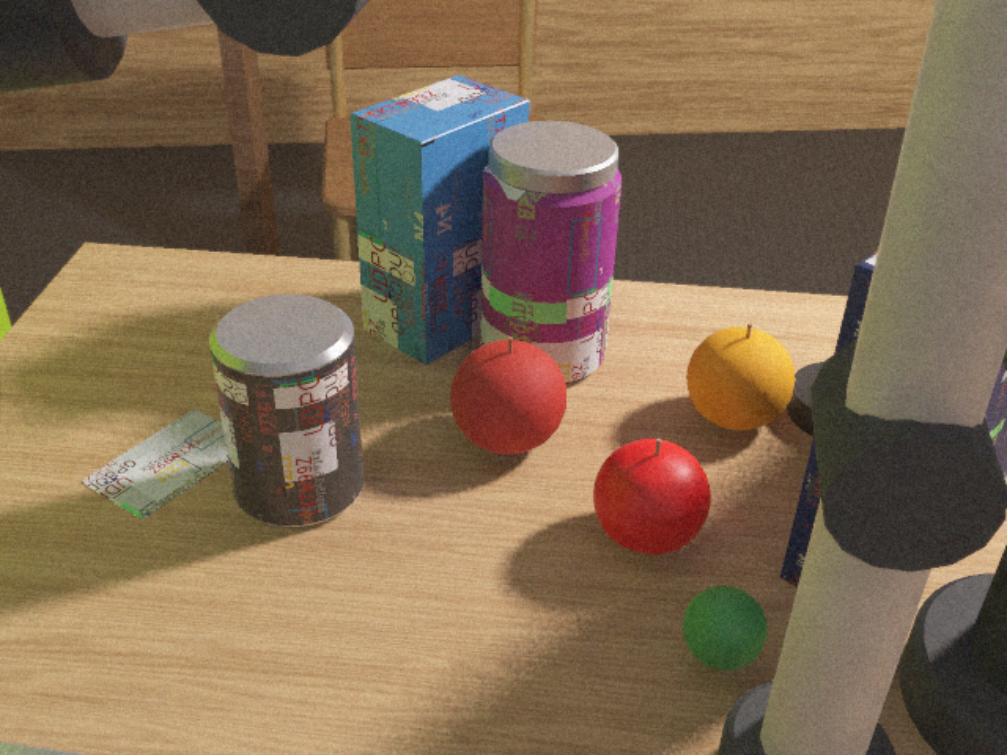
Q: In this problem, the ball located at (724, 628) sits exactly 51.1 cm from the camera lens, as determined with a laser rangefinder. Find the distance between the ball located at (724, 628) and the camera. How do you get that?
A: Depth = 51.1 cm (your figure)
There's nothing to calculate: the depth is 51.1 cm.
